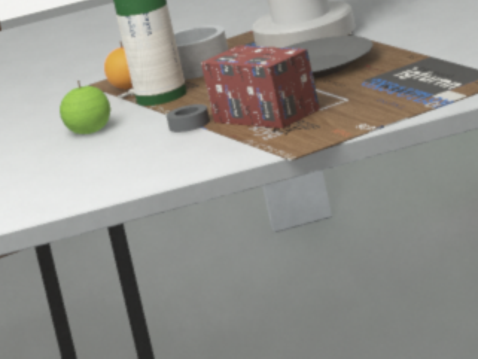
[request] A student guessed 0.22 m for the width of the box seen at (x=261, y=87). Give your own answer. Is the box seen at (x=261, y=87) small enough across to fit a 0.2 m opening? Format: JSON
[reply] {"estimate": true}
